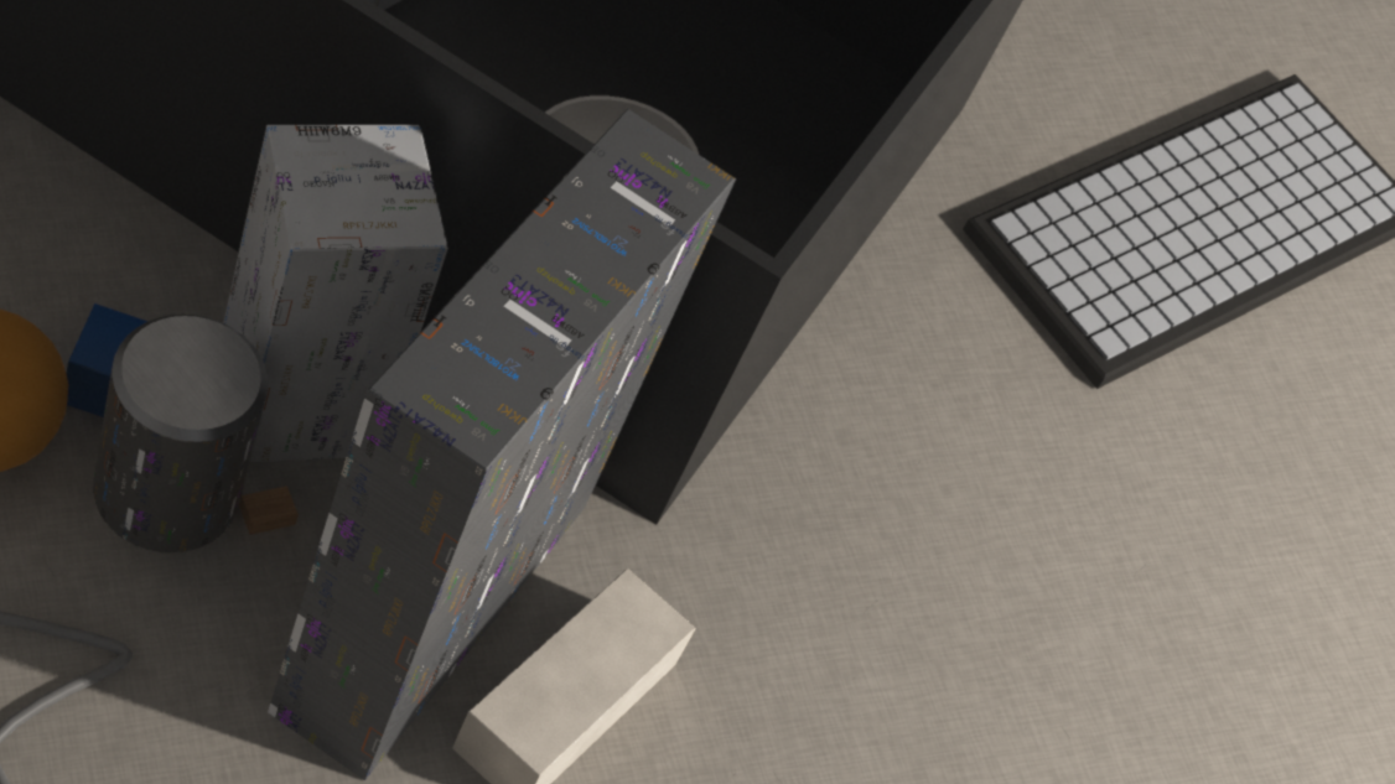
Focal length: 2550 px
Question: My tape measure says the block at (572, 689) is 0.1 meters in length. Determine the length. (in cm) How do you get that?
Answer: Actual size ≈ 10.0 cm (from the question)
Answer: 10.0 cm
